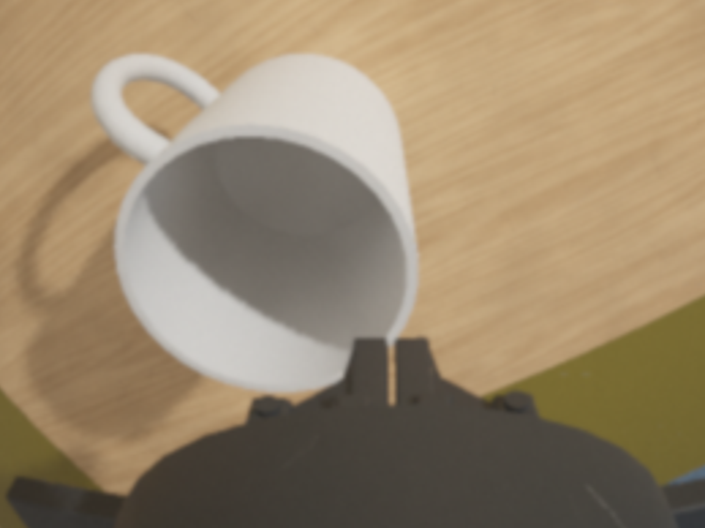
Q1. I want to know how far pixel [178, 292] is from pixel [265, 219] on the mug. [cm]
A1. 8.5 centimetres.

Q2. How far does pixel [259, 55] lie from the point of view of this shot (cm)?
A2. 23.1 centimetres.

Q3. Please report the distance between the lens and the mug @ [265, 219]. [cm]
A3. 26.7 centimetres.

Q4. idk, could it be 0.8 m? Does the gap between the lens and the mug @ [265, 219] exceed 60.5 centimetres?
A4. No.

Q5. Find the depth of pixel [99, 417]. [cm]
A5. 35.2 centimetres.

